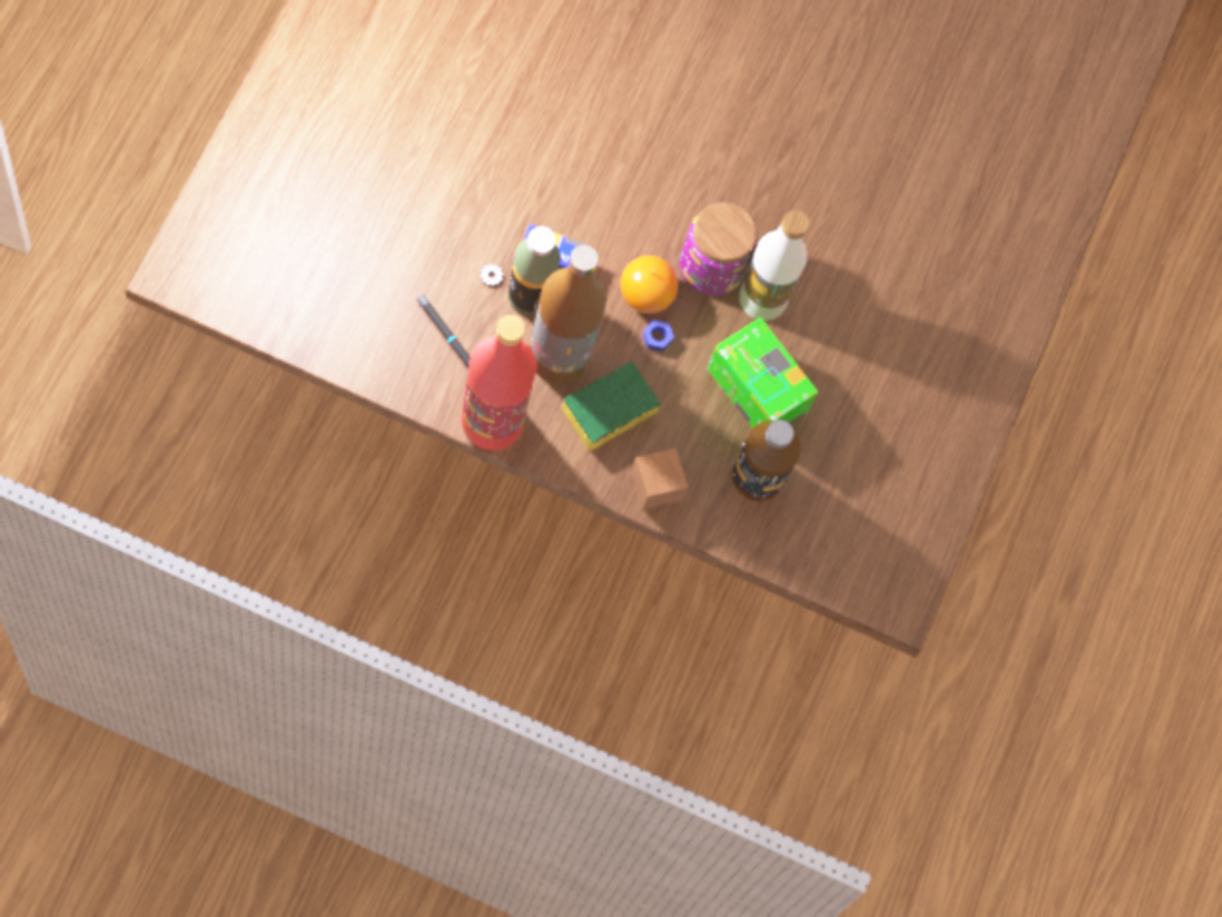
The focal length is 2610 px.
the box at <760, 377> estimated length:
0.13 m.
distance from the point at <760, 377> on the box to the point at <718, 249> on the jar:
0.16 m.
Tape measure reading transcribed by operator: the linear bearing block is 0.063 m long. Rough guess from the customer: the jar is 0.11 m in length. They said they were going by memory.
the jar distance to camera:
3.14 m.
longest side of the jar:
0.12 m.
